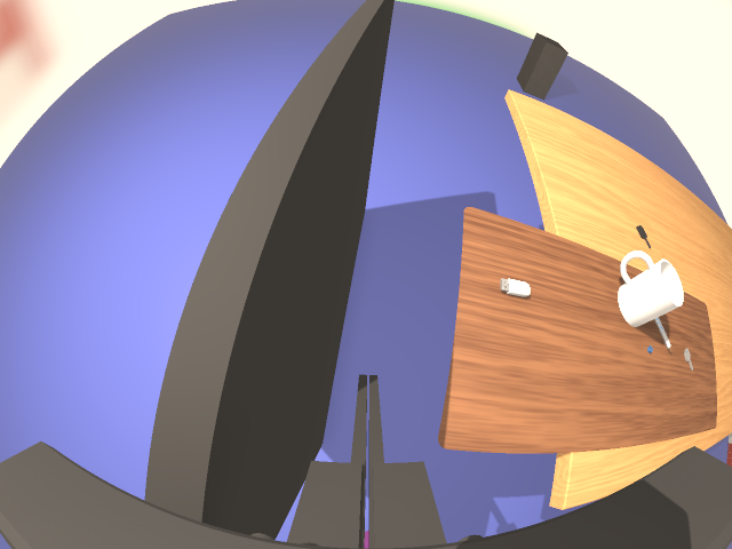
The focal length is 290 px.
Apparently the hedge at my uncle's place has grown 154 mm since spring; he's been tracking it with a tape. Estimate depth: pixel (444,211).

1120 mm.

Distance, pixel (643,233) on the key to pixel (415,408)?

739 mm.

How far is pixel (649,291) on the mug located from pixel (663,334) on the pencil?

137 mm.

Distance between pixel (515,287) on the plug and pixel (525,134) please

358 mm.

